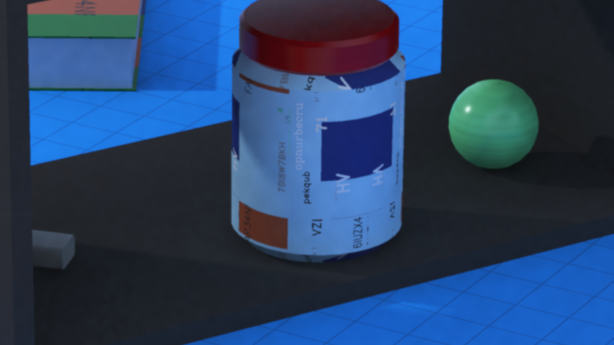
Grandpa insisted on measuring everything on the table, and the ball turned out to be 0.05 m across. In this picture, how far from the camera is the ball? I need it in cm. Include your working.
True size = 5.0 cm (from the question)
Endpoints: (449, 124), (538, 124)
Apparent size = 538 - 449 = 89 px
Focal length ~ 3660 px
Depth = focal length * true size / apparent size = 3660 * 5.0 / 89 = 205.6 cm
